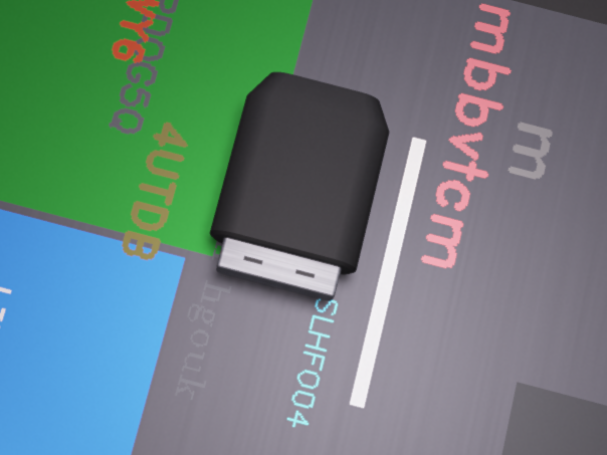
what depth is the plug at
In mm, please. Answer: It's roughly 331 mm from the lens.
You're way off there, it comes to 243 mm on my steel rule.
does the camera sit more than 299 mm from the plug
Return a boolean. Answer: false
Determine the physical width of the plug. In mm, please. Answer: 23 mm
